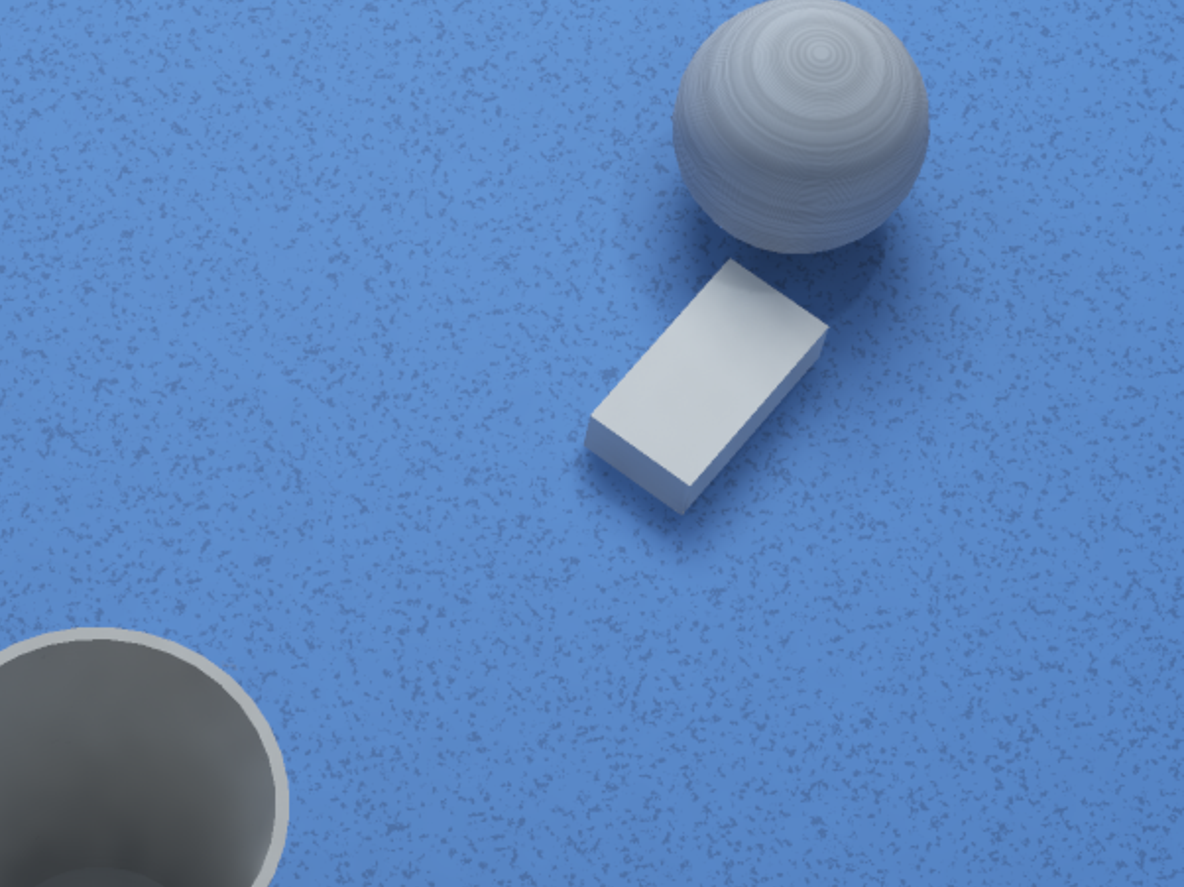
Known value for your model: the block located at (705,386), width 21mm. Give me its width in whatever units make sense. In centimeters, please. 2.1
